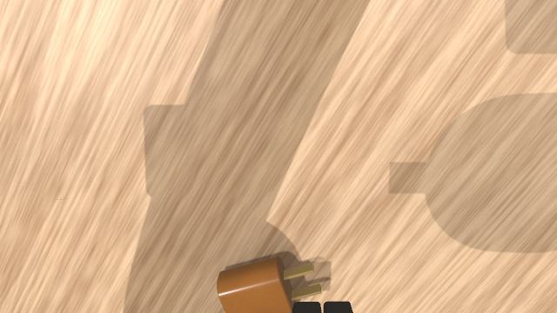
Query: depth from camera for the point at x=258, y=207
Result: It's about 21.2 cm away.
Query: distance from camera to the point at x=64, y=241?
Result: It's about 22.2 cm away.
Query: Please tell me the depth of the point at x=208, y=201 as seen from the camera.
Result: The depth is 21.2 cm.
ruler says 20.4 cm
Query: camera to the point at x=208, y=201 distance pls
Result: The camera is 20.4 cm from the point at x=208, y=201.
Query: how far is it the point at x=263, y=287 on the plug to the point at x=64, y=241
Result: I get 10.3 cm.
